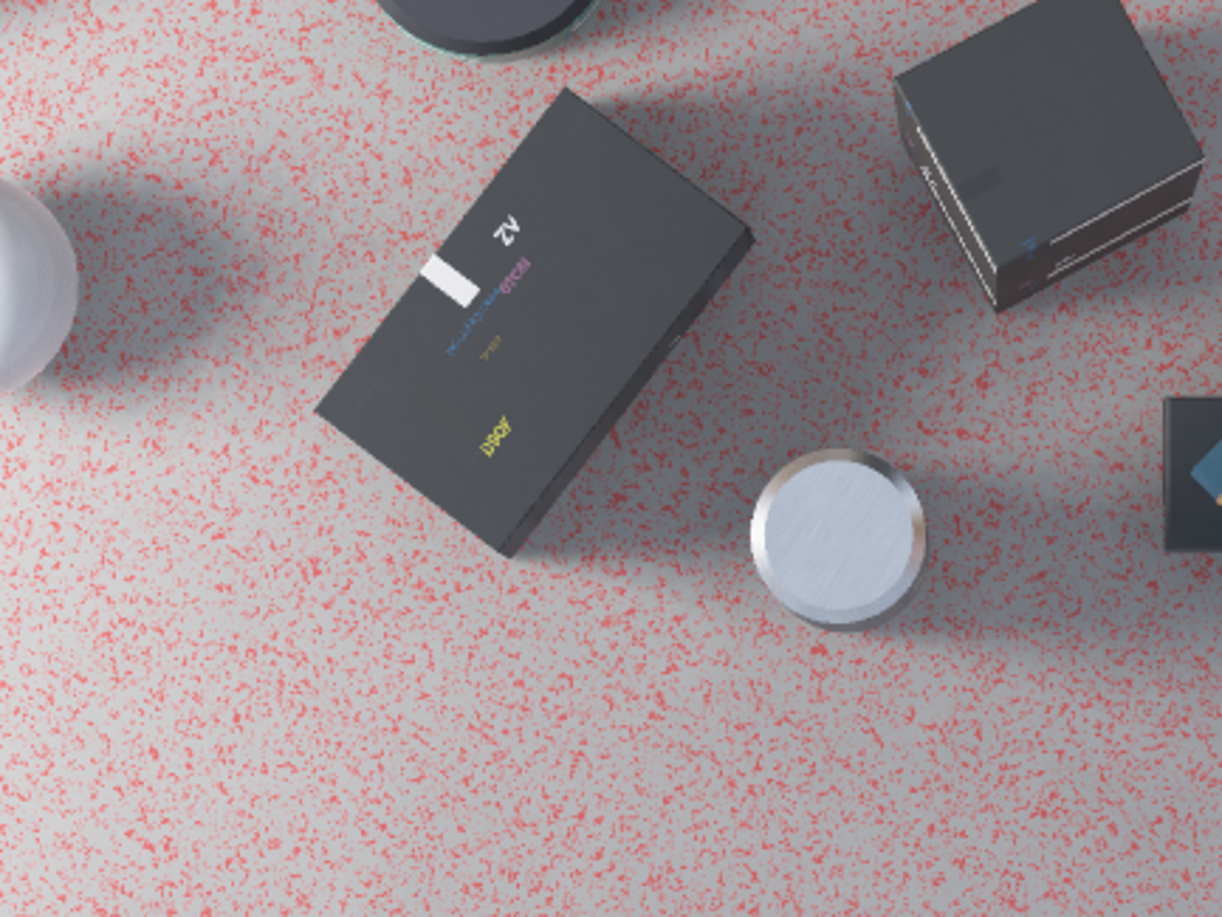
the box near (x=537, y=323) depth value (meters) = 2.35
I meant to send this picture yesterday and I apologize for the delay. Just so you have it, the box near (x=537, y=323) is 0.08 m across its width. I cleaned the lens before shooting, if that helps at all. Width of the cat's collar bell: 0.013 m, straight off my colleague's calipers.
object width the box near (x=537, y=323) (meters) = 0.08
